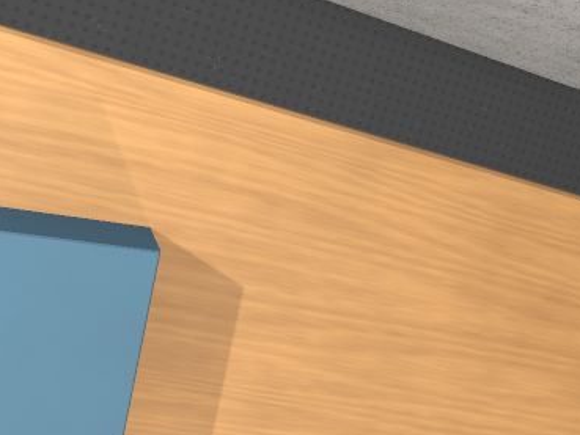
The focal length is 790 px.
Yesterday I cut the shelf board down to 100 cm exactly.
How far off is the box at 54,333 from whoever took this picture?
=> about 32 cm
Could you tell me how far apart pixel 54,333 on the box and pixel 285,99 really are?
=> about 96.7 cm
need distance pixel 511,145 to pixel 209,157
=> about 112 cm
